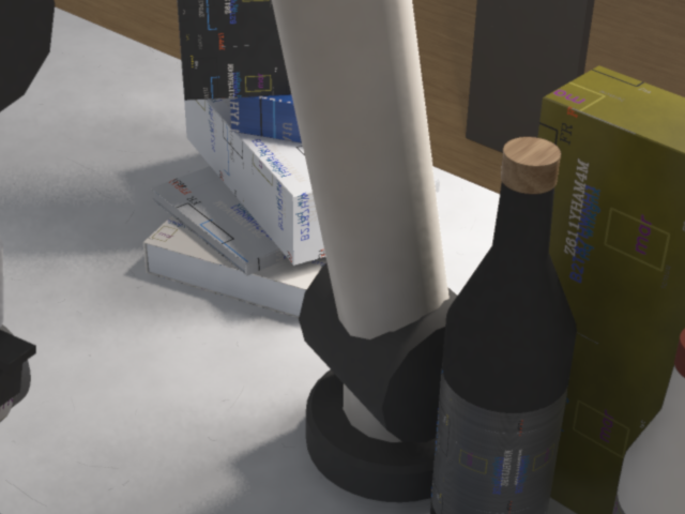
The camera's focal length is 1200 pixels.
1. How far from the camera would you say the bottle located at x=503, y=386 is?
67.7 cm.
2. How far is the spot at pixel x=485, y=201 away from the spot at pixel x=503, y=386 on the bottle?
49.5 cm.
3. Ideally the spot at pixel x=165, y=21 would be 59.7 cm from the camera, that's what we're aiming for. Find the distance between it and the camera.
337.4 cm.
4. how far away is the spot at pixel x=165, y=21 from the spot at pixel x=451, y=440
281.6 cm.
